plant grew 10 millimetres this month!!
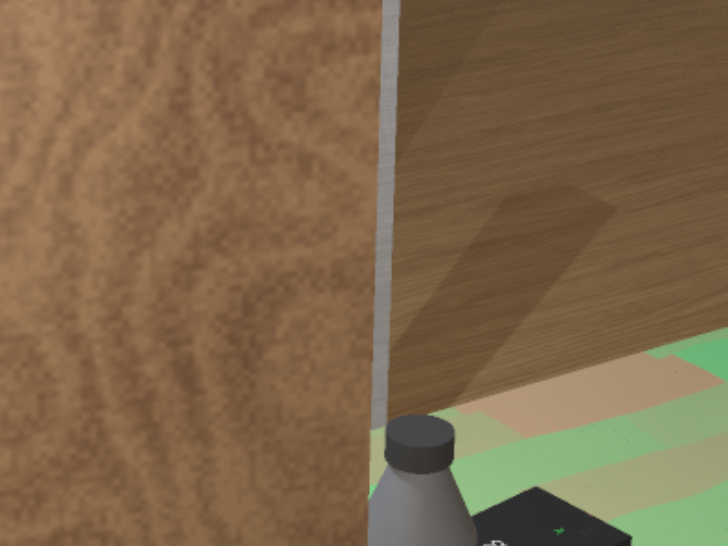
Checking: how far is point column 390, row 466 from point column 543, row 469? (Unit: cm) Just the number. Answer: 31.9
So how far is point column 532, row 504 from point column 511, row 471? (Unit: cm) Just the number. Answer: 8.6
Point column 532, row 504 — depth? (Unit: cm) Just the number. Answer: 100.1
